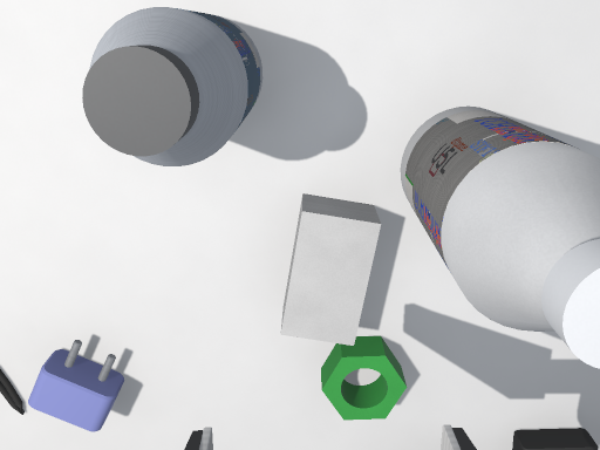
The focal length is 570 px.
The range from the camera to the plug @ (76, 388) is 294 mm.
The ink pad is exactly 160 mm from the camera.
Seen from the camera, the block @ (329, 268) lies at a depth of 264 mm.
